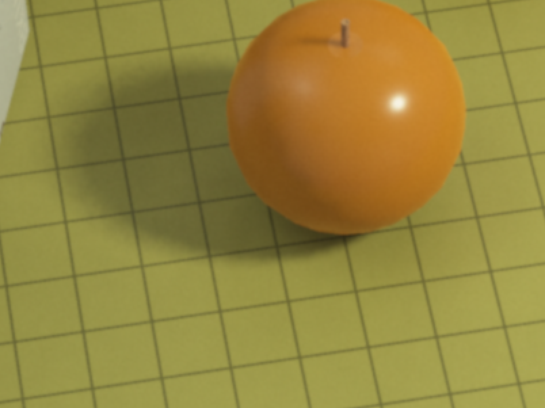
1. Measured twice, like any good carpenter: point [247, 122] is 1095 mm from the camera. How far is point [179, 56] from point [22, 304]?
120 mm
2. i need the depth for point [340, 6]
1103 mm
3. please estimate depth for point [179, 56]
1183 mm
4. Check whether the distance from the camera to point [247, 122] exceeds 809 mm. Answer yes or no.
Yes
